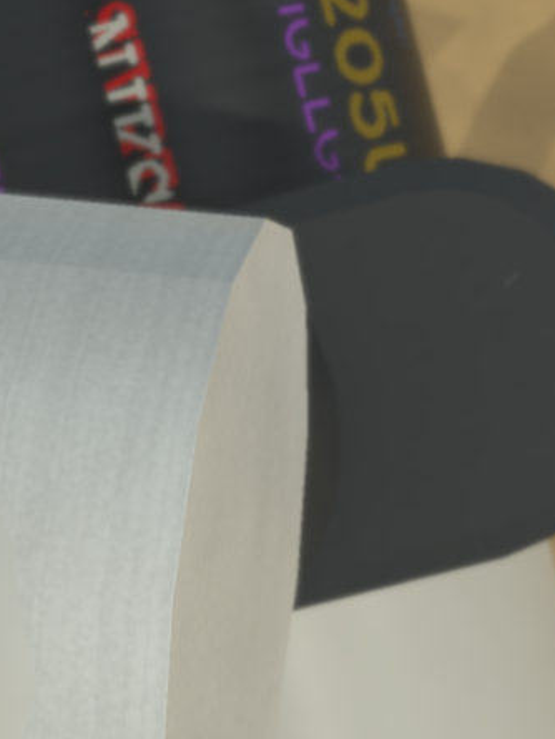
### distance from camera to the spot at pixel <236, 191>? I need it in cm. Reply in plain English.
Roughly 53.9cm.

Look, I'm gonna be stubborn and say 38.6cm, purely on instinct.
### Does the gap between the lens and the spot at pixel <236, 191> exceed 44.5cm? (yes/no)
yes

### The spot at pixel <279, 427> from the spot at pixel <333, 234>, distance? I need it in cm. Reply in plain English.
It comes to 13.2cm.

